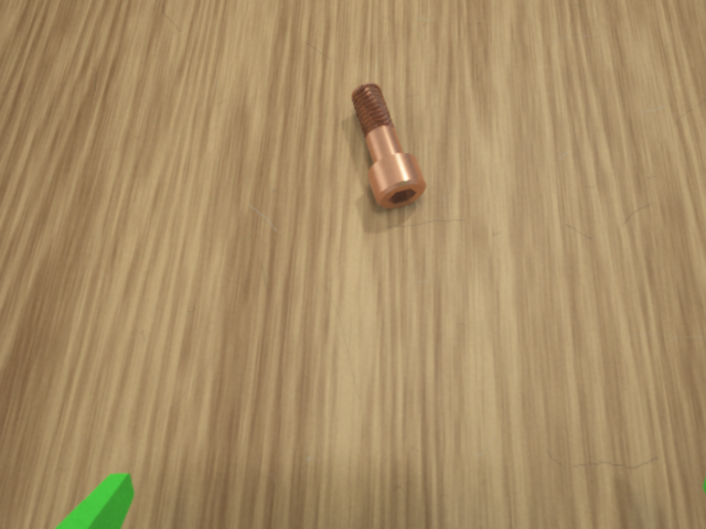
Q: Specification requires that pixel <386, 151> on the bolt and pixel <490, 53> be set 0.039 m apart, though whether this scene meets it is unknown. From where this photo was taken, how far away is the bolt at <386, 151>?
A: 0.151 m
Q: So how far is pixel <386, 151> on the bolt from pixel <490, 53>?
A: 0.061 m
